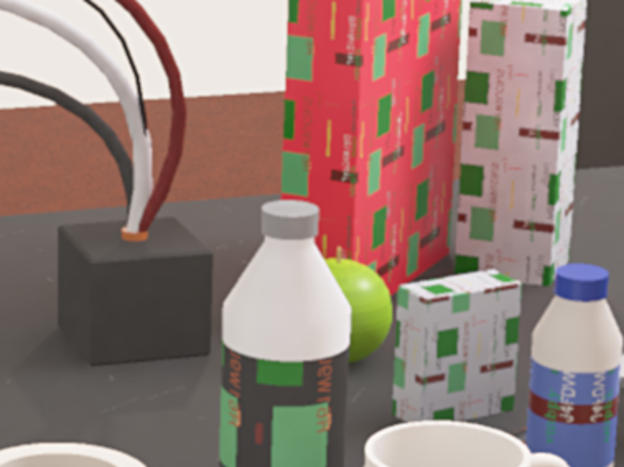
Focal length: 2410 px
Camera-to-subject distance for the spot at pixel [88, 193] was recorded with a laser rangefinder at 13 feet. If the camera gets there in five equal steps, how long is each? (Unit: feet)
2.6 feet.
